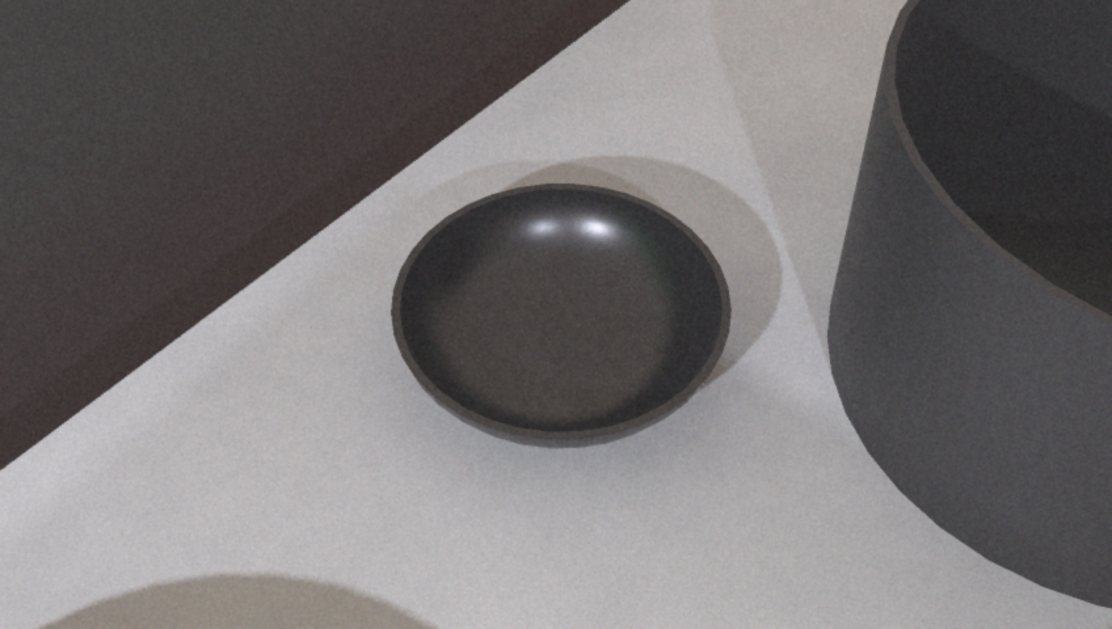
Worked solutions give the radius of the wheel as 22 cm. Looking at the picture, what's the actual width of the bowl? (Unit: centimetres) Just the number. 11.3
